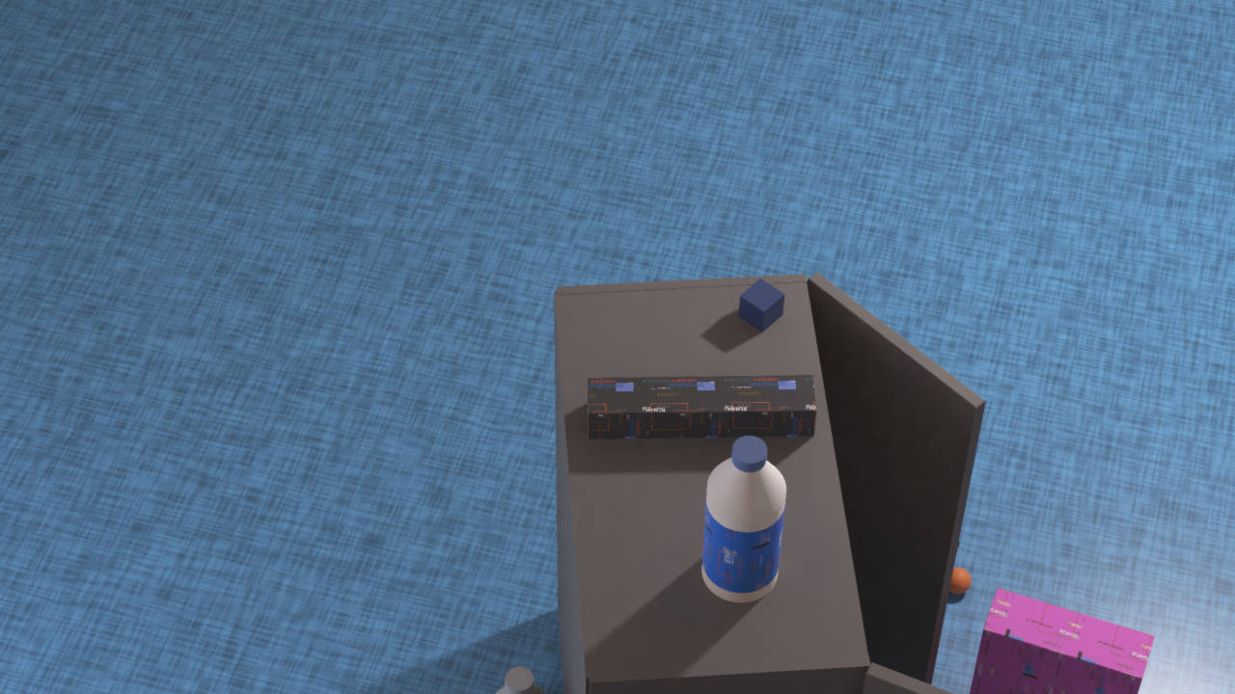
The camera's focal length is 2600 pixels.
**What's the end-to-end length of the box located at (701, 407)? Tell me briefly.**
Around 21 centimeters long.

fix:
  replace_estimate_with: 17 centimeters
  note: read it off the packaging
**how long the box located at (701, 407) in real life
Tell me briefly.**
It's 17 centimeters long.

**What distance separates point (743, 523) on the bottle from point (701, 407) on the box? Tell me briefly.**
I get 17 centimeters.

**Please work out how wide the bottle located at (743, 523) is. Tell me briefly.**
5 centimeters

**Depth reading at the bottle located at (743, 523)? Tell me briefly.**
179 centimeters from the camera.

